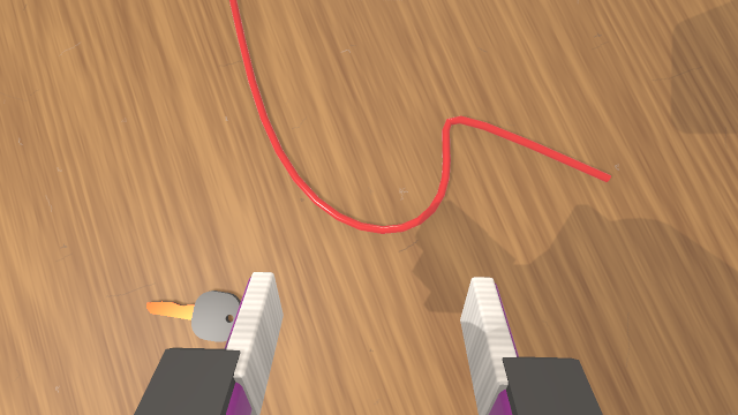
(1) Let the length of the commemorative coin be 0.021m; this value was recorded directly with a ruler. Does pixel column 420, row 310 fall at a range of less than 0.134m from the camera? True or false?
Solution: False
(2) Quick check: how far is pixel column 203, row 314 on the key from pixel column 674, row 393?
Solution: Measured in 3D, the distance from pixel column 203, row 314 on the key to pixel column 674, row 393 is 0.229m.
